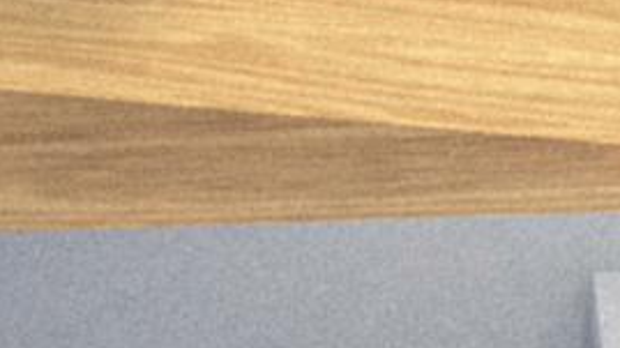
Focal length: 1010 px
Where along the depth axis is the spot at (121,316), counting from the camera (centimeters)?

Approximately 203.2 cm.

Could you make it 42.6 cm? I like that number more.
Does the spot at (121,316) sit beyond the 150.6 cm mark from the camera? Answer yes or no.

Yes.

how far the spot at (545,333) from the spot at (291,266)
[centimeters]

Approximately 53.1 cm.

